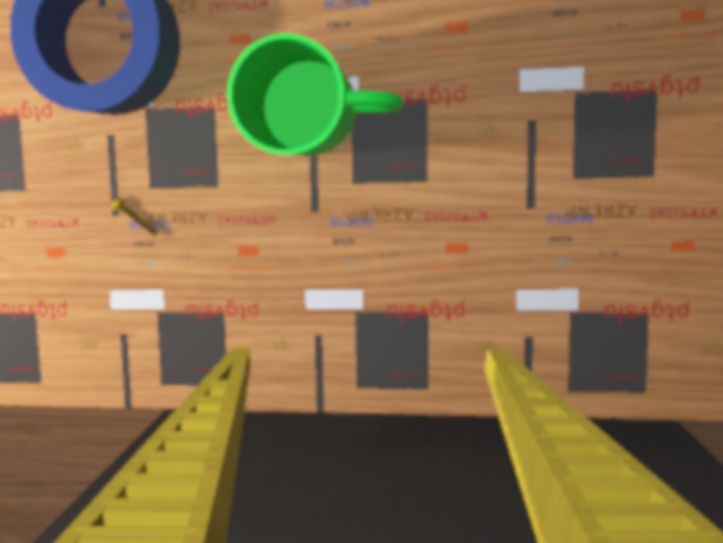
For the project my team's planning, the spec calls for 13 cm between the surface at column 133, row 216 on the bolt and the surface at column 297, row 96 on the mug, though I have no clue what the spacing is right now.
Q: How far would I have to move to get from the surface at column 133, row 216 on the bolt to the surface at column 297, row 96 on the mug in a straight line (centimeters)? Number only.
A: 16
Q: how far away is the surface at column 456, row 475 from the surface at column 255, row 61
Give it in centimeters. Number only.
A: 65
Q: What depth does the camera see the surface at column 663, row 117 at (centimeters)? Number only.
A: 52
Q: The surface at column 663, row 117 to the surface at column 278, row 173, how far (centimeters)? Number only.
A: 29
